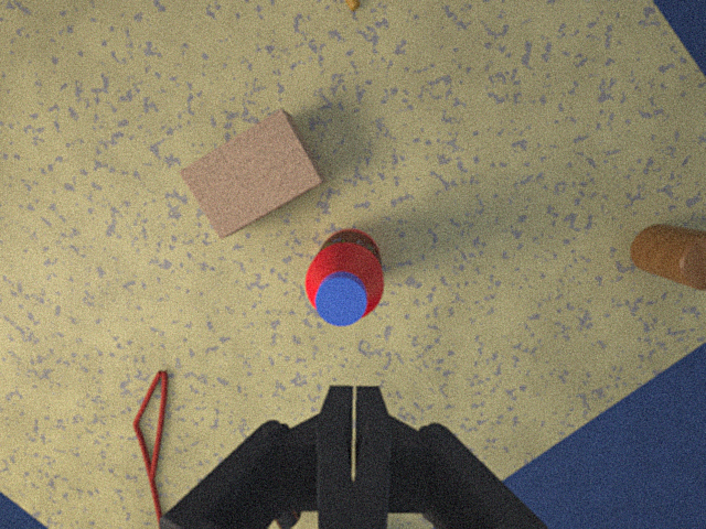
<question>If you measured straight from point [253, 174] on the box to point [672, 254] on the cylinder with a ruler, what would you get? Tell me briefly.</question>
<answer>Looks like 31.4 cm.</answer>
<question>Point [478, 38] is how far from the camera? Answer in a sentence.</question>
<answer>It's 28.7 cm away.</answer>
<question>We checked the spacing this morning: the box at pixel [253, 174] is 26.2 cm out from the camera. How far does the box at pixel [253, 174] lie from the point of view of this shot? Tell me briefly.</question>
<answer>26.2 cm from the camera.</answer>
